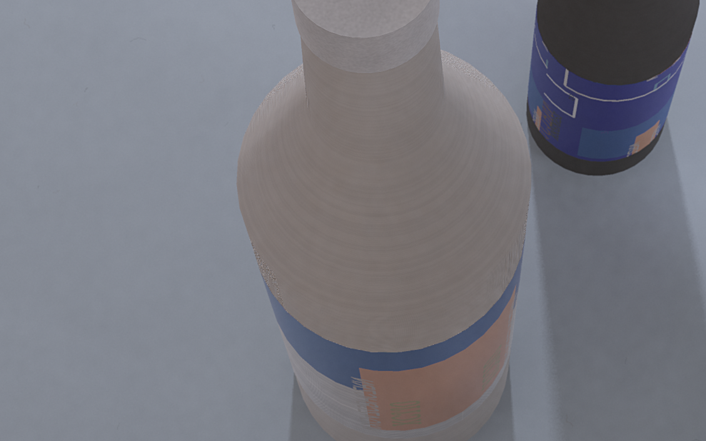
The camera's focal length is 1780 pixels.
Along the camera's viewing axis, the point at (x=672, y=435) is 62 centimeters out.
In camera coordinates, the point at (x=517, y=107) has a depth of 66.4 centimeters.
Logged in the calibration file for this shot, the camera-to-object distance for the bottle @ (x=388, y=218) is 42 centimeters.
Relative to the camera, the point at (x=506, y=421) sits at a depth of 62.5 centimeters.
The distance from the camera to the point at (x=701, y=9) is 67.3 centimeters.
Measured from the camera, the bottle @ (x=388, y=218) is 42 centimeters away.
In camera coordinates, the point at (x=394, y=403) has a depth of 53.7 centimeters.
